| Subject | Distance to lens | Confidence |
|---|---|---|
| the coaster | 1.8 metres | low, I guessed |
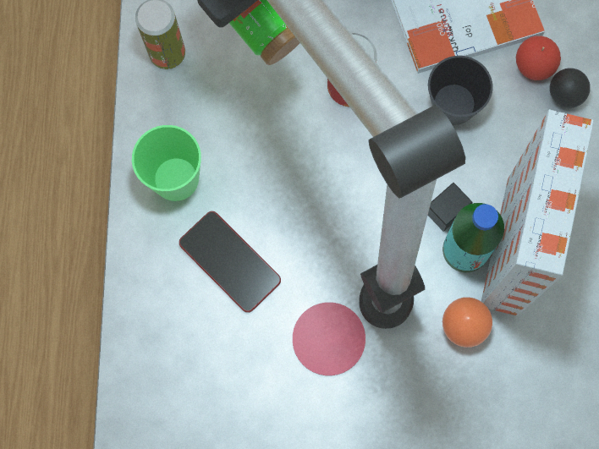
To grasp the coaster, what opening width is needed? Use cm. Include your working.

Depth ≈ 155.2 cm
Endpoints: (292, 338), (365, 338)
Apparent size = 365 - 292 = 73 px
Focal length ≈ 1140 px
Physical size = depth · apparent size / focal length = 155.2 · 73 / 1140 = 9.9 cm
